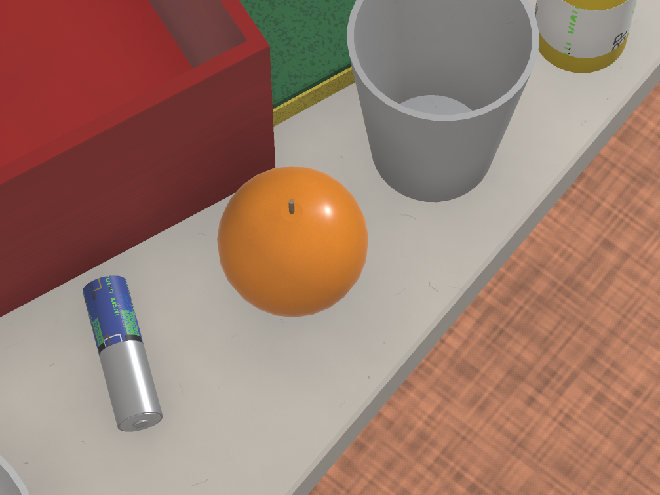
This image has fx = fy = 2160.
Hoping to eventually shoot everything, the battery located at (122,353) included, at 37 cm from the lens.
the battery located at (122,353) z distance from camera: 97.7 cm
